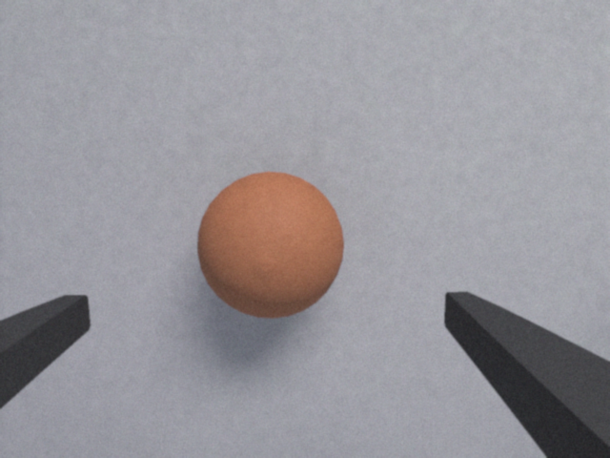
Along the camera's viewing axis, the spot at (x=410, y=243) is 0.242m out.
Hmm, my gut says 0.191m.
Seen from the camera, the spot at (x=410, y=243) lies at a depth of 0.242m.
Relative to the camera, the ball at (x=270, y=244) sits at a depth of 0.174m.
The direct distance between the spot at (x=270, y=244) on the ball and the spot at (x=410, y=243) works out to 0.098m.
